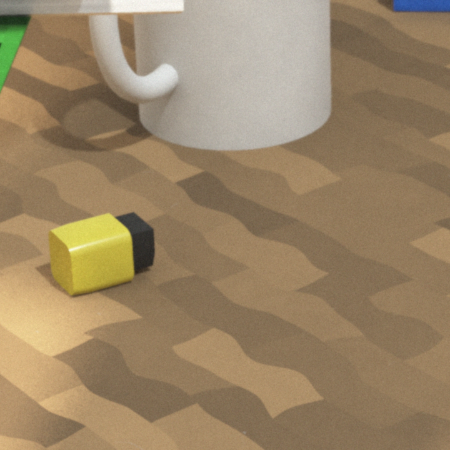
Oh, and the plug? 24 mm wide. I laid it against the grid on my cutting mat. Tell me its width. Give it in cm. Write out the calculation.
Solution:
True span ≈ 2.4 cm (from the question)
Answer: 2.4 cm
